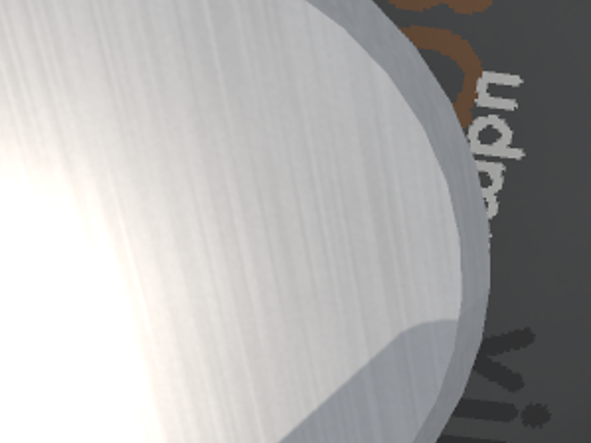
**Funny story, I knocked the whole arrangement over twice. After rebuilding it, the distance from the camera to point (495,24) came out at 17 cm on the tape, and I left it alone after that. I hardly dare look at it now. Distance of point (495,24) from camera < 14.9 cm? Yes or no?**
No.

